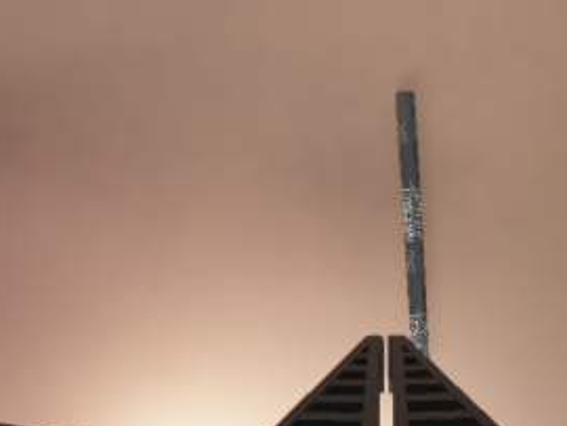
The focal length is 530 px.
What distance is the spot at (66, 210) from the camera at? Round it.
27 cm
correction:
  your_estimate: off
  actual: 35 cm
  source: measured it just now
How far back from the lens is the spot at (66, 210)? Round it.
35 cm
